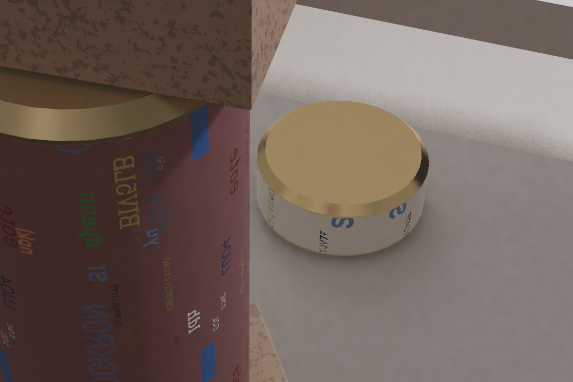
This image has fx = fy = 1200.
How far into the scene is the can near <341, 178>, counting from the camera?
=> 58 centimetres.
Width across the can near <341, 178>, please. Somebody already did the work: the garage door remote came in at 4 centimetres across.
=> 8 centimetres.
